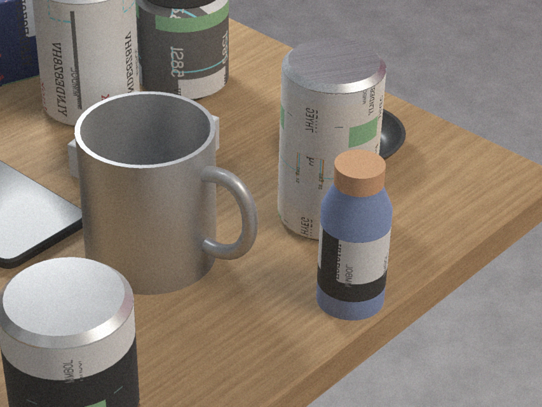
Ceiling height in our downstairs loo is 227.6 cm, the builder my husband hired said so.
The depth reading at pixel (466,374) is 182.6 cm.
